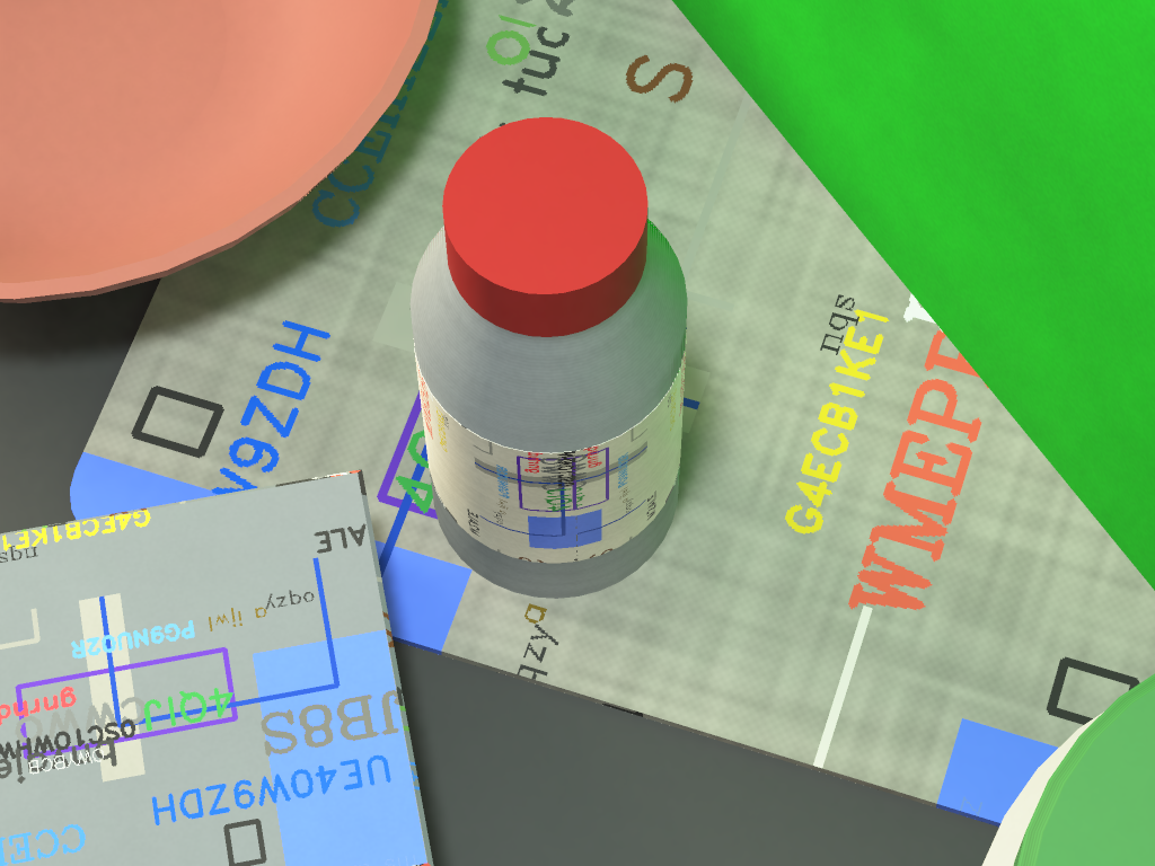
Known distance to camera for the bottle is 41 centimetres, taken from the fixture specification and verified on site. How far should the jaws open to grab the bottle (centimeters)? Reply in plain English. 3.8 cm
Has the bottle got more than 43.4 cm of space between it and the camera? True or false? false
